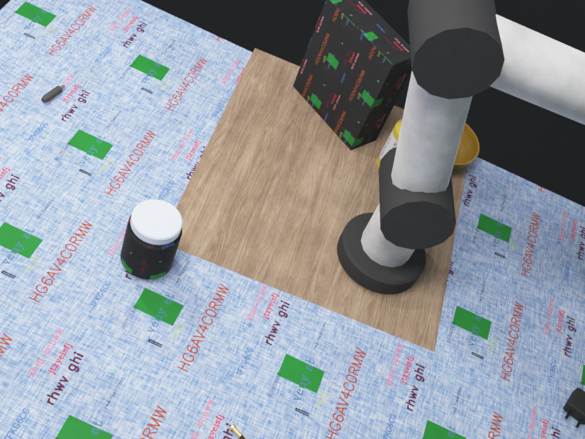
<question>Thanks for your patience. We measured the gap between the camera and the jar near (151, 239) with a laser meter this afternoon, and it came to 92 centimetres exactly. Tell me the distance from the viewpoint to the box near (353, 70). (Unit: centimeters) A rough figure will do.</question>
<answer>It's 114 centimetres away.</answer>
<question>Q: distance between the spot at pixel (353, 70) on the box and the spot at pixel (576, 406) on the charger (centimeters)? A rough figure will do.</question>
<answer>It comes to 49 centimetres.</answer>
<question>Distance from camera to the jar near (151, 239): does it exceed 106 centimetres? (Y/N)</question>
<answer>N</answer>
